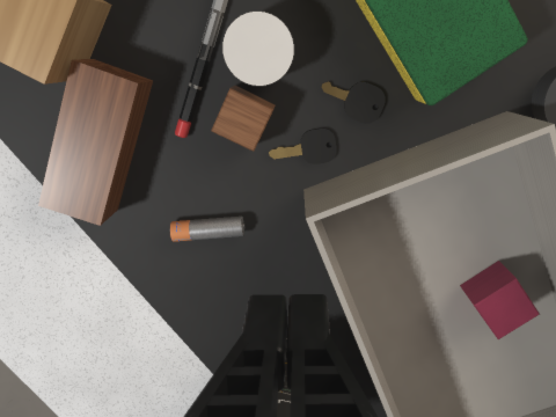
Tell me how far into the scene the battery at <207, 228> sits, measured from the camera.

35.9 centimeters

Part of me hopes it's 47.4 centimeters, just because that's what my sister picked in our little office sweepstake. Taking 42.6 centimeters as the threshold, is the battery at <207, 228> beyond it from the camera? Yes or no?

no

